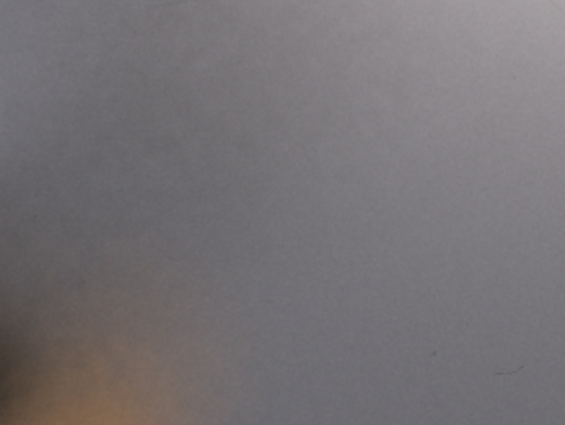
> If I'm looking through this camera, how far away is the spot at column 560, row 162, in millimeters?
158 millimeters.
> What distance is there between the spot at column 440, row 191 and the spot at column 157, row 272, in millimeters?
54 millimeters.
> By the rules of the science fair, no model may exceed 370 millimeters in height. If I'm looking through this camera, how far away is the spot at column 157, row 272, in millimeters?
170 millimeters.
